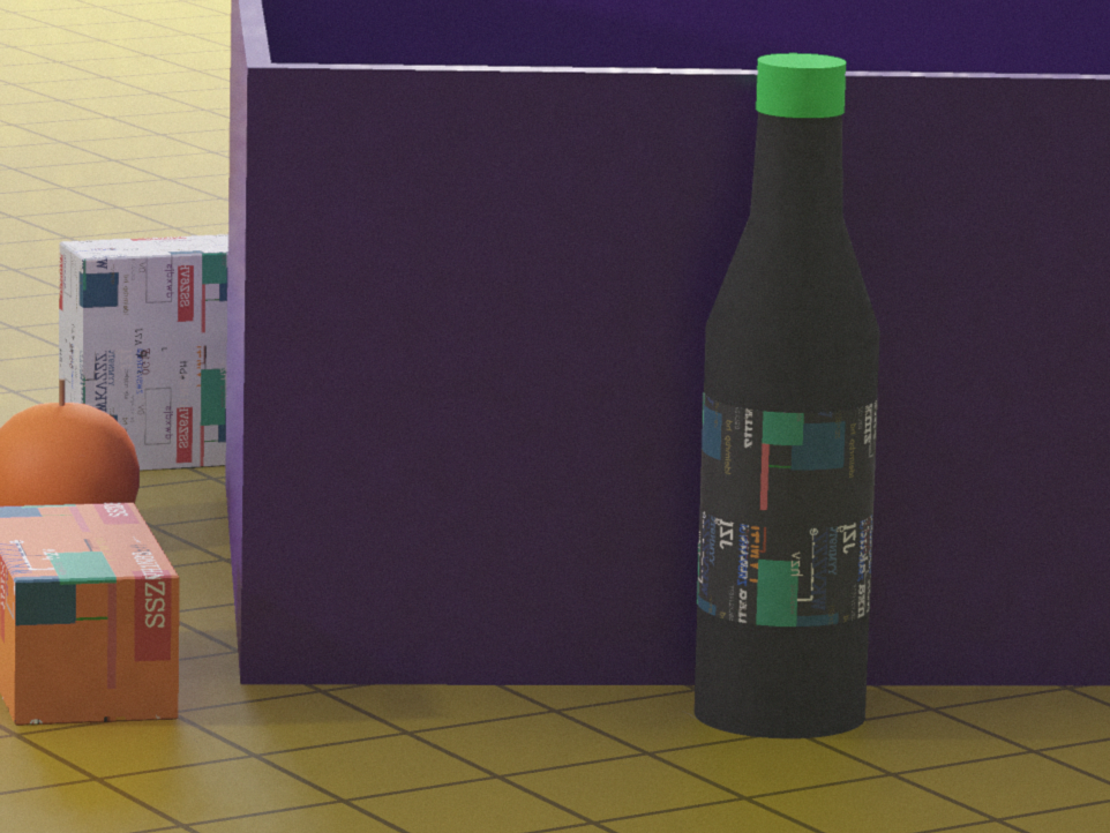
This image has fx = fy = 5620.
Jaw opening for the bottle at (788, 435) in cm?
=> 6
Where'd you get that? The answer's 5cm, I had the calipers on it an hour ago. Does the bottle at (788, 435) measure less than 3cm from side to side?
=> no
